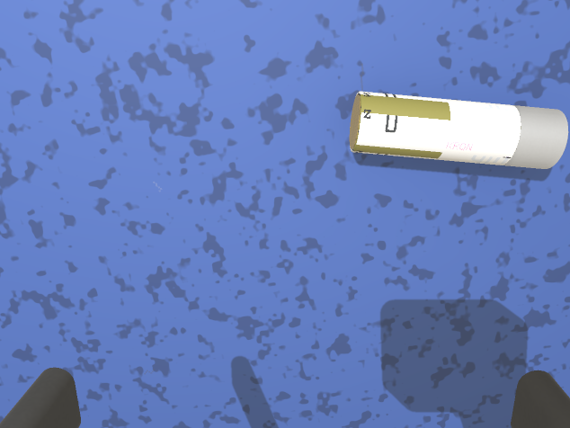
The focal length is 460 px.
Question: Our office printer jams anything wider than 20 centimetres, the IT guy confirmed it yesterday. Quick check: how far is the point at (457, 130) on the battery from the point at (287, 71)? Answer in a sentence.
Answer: The vector from the point at (457, 130) on the battery to the point at (287, 71) has a length of 6.3 centimetres.

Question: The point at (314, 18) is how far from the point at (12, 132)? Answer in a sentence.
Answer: The 3D distance between the point at (12, 132) and the point at (314, 18) comes to 12 centimetres.

